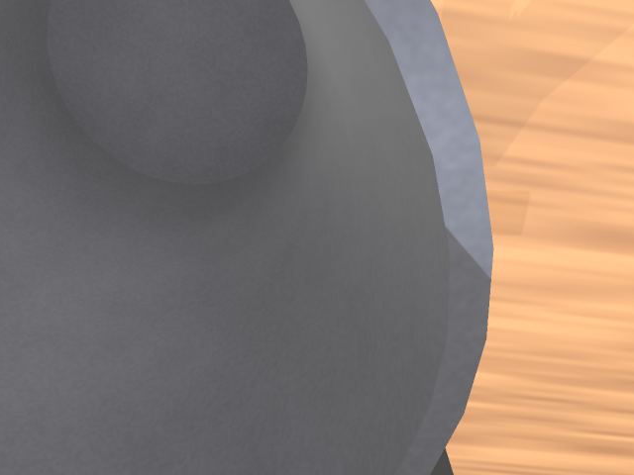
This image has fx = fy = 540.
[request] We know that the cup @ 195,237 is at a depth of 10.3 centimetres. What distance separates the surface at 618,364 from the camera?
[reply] 14.6 centimetres.
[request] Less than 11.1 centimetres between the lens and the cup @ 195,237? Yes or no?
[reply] Yes.
